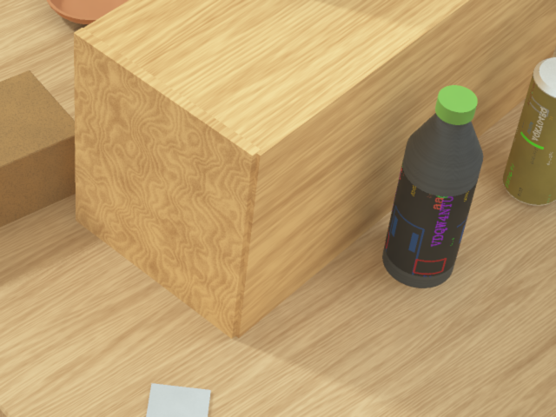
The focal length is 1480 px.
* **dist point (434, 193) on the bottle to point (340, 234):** 4.3 inches
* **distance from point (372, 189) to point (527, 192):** 6.1 inches
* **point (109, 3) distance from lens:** 56.5 inches
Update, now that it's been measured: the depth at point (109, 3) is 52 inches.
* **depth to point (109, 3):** 52 inches
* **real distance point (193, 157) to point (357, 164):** 5.7 inches
